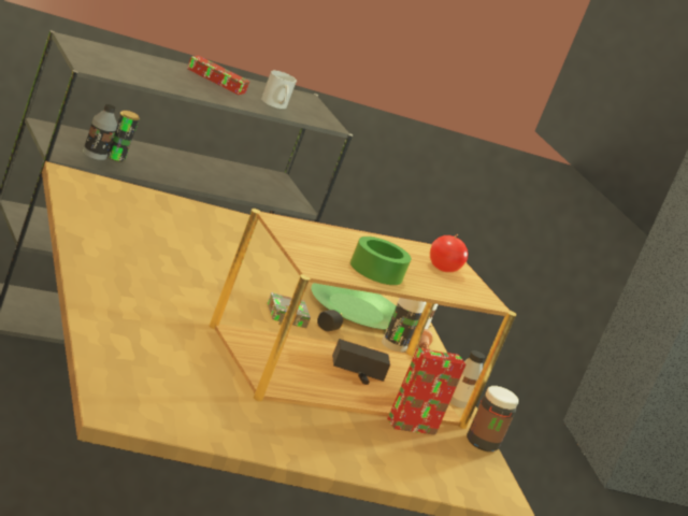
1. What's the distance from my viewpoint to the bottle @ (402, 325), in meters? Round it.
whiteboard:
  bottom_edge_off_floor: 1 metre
3.7
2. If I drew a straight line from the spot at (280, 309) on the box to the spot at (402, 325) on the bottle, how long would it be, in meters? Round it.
0.3
